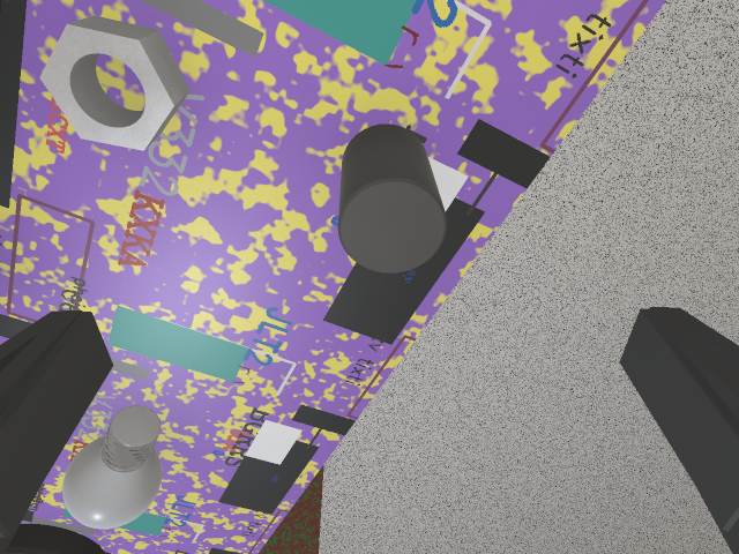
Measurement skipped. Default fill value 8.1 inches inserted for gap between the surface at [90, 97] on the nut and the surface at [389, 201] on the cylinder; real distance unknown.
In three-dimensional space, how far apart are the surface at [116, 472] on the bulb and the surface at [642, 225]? 42.6 inches
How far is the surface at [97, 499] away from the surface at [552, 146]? 11.5 inches
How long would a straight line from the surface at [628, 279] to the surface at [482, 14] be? 43.5 inches
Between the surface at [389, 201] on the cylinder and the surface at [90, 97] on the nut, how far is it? 4.7 inches
